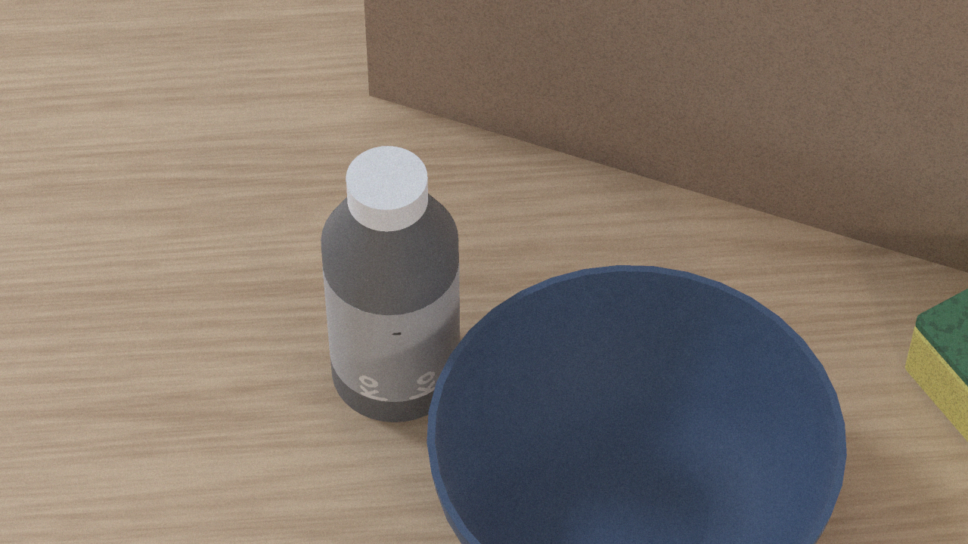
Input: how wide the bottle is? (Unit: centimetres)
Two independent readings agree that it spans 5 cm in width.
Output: 5 centimetres
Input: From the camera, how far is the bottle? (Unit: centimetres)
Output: 92 centimetres
